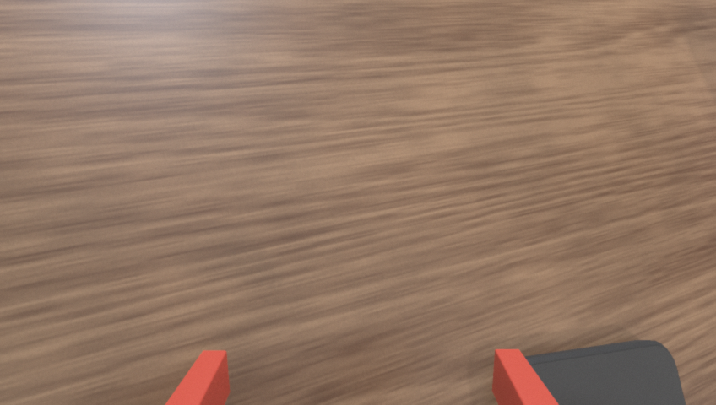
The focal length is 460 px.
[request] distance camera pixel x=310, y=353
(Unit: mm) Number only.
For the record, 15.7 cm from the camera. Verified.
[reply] 157
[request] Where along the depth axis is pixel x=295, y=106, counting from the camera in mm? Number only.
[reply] 179
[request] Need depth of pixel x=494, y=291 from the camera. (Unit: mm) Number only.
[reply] 188
